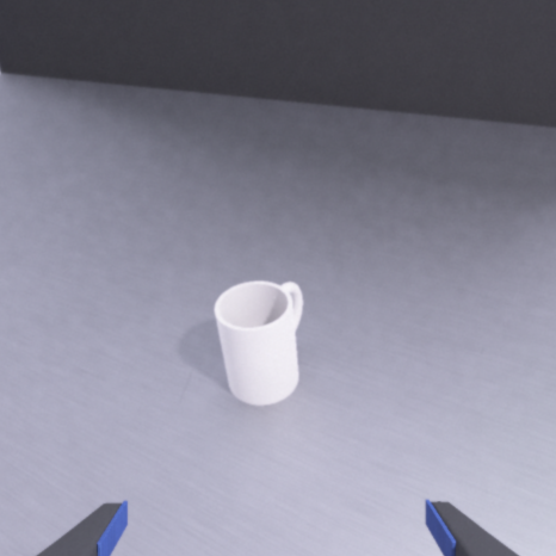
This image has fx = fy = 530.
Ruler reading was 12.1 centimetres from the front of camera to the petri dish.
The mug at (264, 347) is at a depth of 43.3 centimetres.
